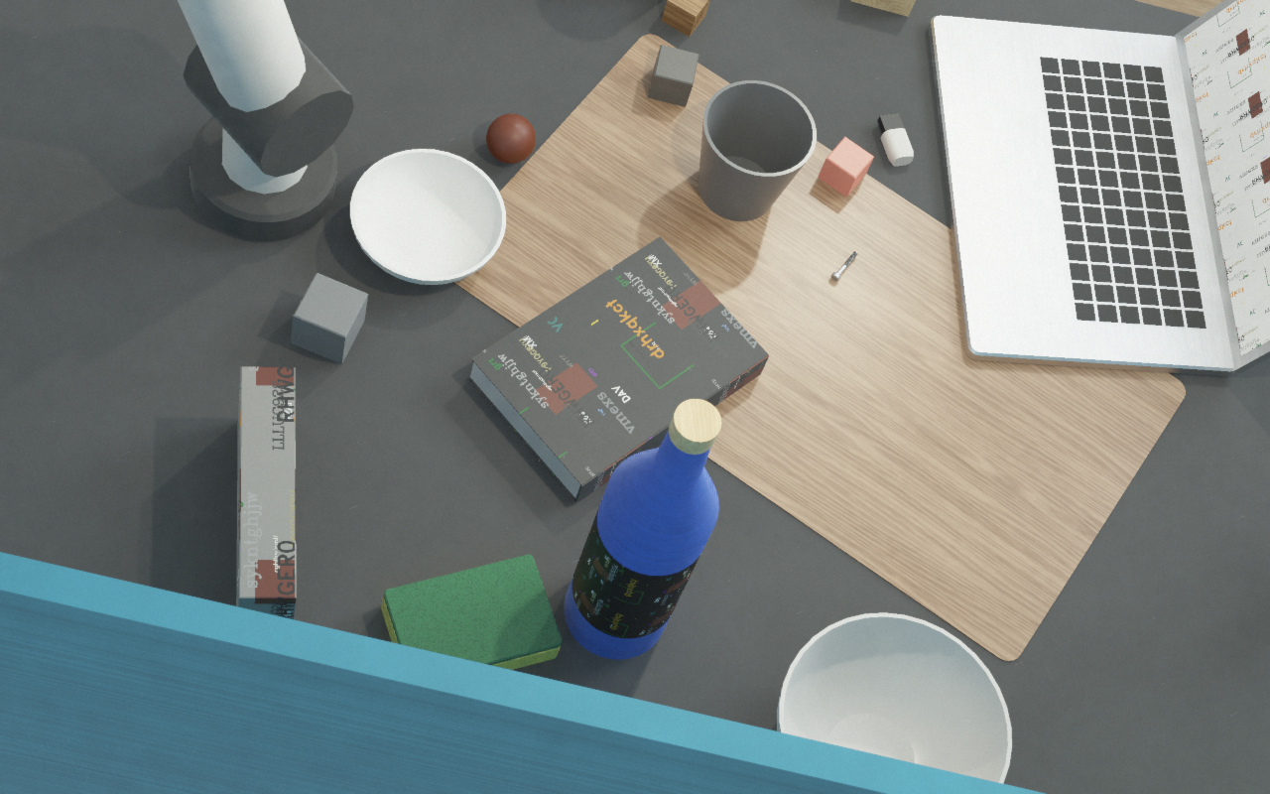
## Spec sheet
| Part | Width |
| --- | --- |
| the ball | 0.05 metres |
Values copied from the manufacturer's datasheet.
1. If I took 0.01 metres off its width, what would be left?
0.04 metres.
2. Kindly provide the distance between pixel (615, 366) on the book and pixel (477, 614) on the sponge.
0.3 metres.
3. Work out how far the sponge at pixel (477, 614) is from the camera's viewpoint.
2.08 metres.
